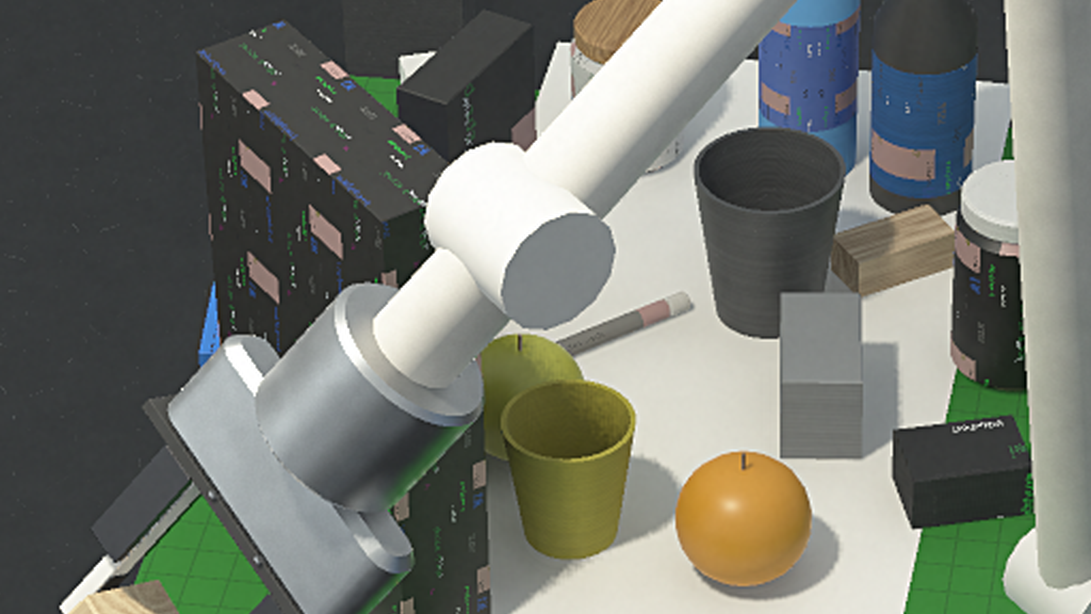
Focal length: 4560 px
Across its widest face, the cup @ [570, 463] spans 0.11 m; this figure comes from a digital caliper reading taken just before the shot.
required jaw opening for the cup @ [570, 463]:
0.11 m.
